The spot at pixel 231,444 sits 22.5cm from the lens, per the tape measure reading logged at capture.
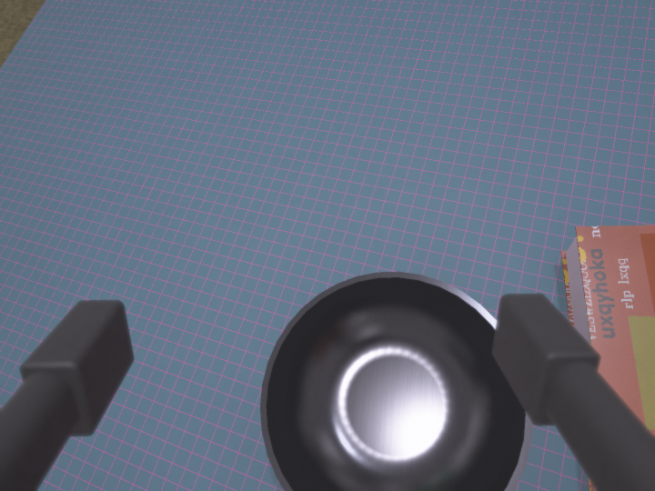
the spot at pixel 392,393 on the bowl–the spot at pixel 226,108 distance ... 20cm.
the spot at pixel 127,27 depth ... 35.7cm.
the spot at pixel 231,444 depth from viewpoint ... 22.5cm.
